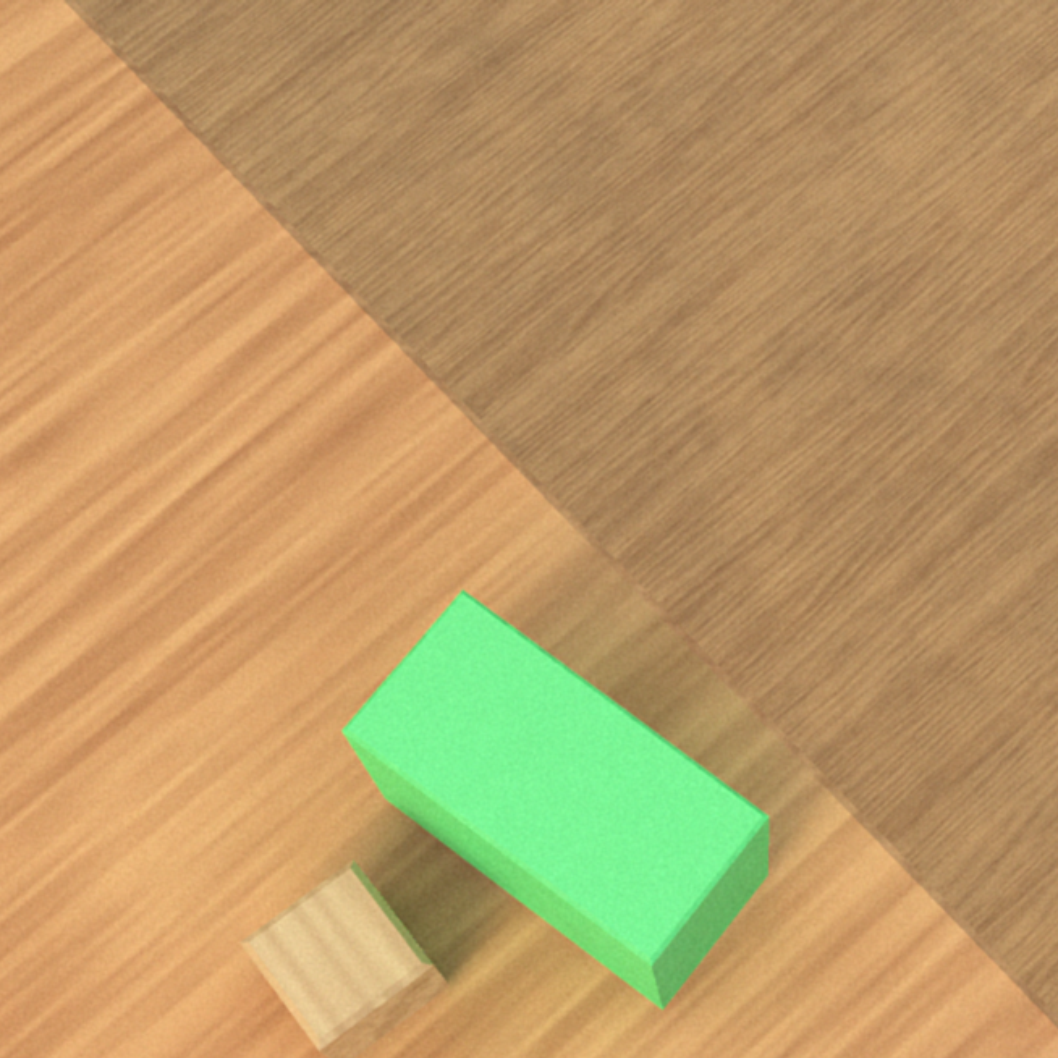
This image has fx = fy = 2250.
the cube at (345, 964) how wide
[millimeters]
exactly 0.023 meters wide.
23 millimetres
